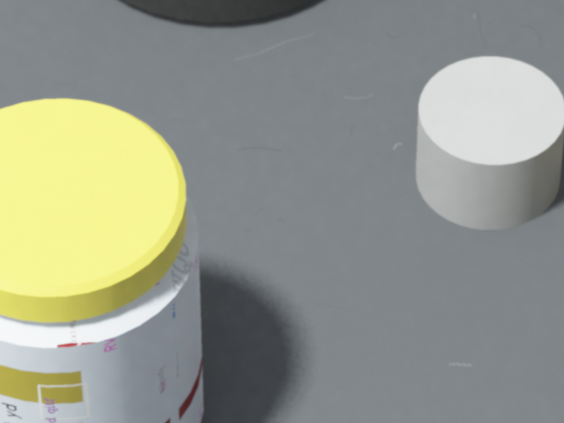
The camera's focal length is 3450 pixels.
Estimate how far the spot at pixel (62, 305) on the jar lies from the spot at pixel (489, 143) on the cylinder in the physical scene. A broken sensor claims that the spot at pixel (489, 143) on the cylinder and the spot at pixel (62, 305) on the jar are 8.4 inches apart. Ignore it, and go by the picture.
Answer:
7.2 inches or so.
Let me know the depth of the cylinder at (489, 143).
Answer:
Its depth is about 41.6 inches.
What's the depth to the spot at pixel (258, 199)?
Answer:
Roughly 42.6 inches from the viewpoint.
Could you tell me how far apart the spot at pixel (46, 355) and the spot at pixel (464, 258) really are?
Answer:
Close to 6.9 inches.
